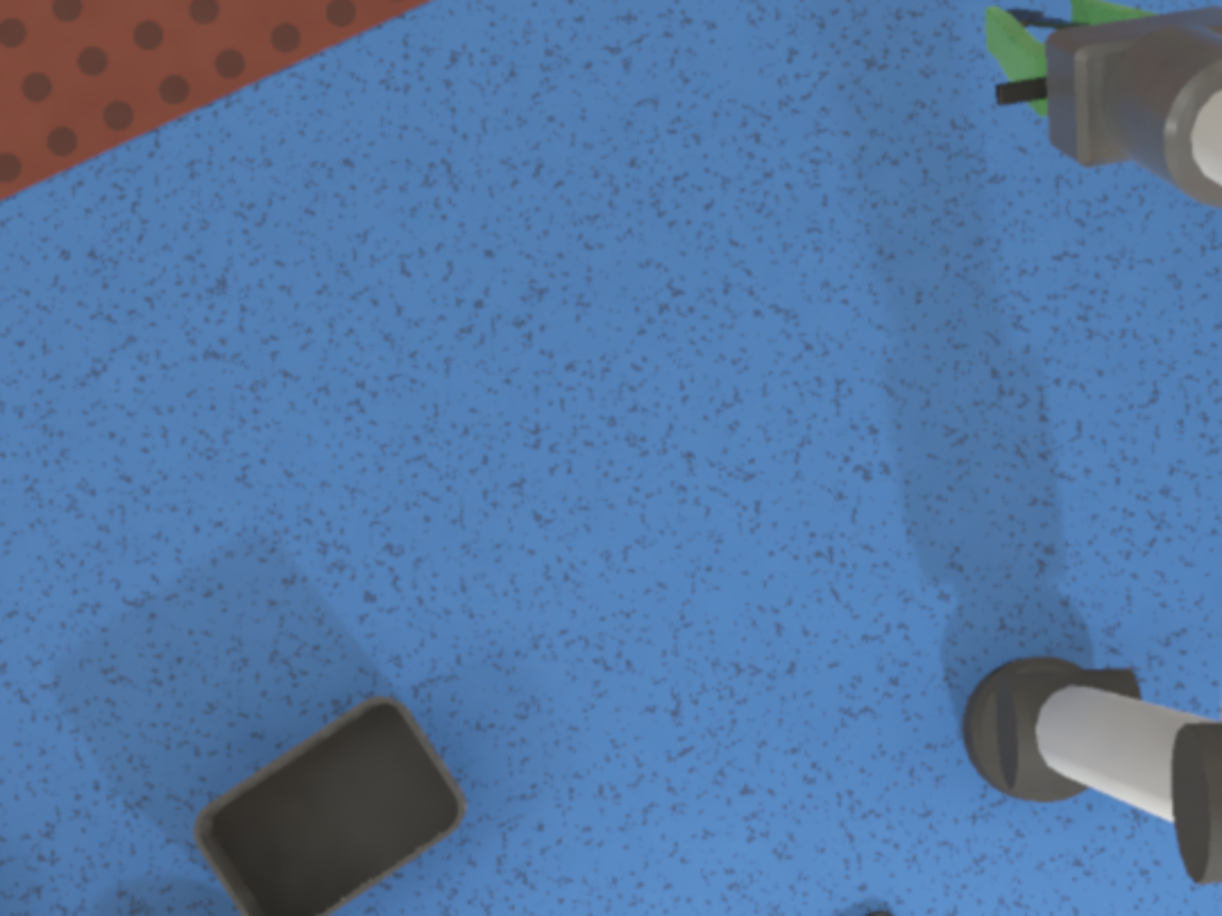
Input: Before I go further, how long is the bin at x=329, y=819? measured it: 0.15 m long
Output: 0.15 m
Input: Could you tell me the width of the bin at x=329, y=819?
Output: 0.1 m
